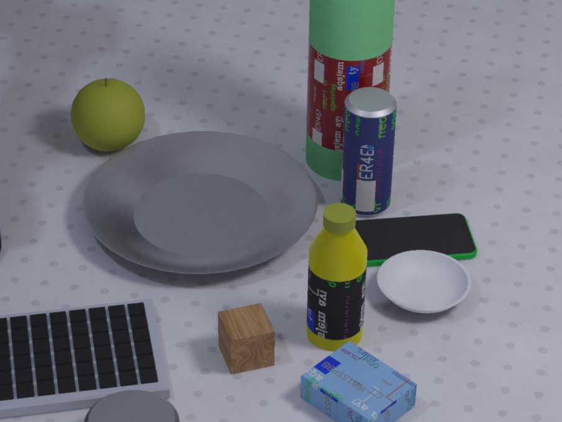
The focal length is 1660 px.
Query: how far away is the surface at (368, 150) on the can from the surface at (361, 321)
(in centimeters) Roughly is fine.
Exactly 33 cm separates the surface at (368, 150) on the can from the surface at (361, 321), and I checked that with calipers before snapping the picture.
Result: I get 33 cm.
